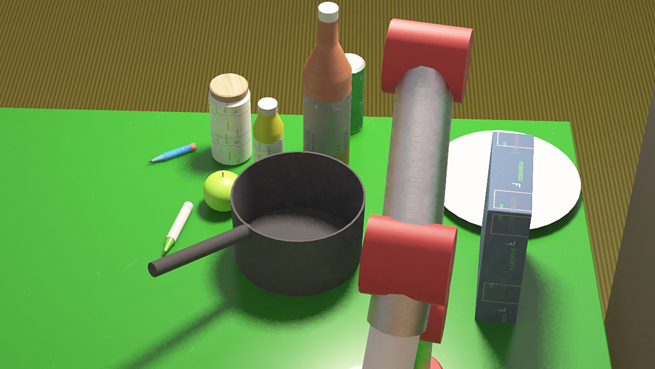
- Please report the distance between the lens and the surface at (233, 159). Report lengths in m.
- 2.23 m
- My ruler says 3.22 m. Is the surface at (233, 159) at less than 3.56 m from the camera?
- yes
